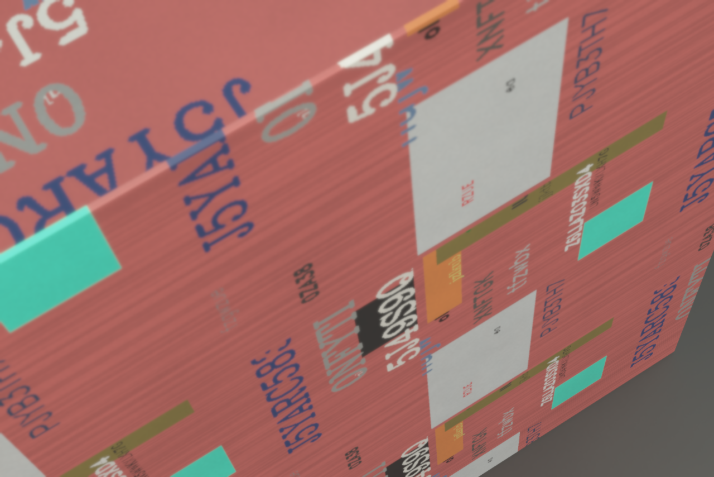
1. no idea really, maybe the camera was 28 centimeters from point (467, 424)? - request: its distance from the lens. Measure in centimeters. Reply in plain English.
Approximately 38.9 centimeters.
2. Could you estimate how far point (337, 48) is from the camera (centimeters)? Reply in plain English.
It's about 19.8 centimeters away.
